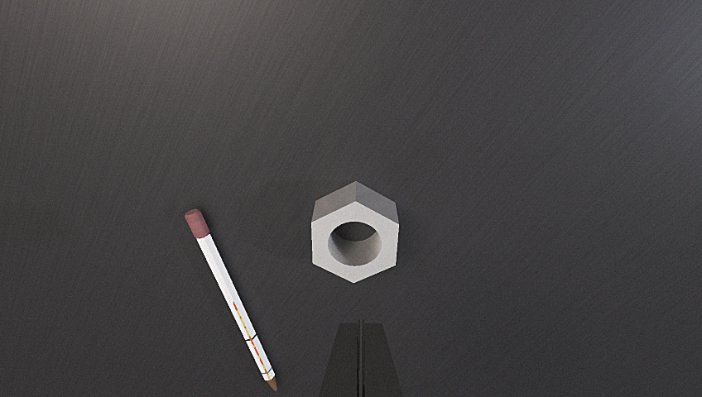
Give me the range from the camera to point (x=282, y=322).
About 9 inches.

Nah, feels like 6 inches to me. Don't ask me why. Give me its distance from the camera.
About 9 inches.

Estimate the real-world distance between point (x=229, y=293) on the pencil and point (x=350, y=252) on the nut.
About 3 inches.

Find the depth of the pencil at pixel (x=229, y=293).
About 8 inches.

